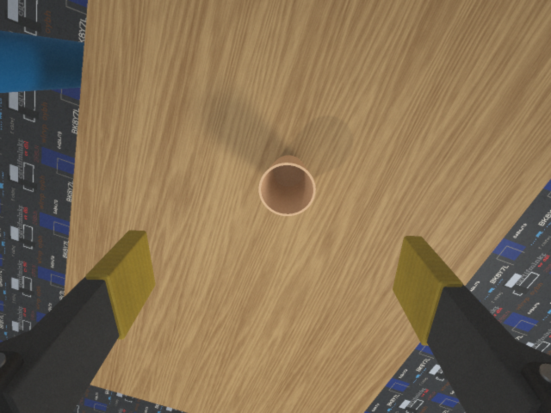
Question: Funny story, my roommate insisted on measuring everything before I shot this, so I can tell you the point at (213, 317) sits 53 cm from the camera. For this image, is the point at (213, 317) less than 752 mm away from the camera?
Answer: yes

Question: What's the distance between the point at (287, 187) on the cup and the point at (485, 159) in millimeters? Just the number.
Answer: 261

